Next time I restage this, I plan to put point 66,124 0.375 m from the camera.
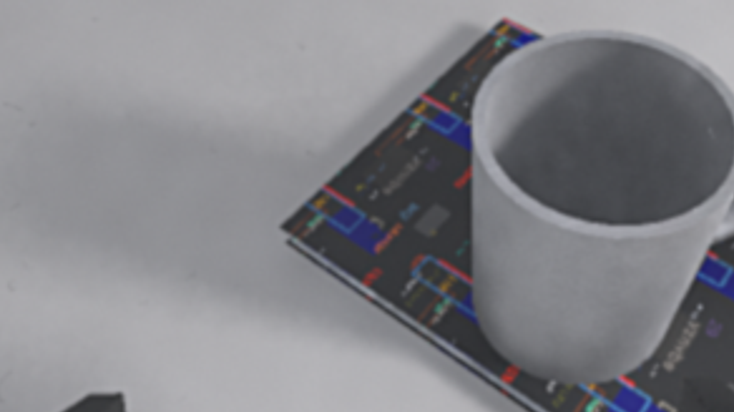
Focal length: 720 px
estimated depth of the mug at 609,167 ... 0.217 m
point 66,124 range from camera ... 0.315 m
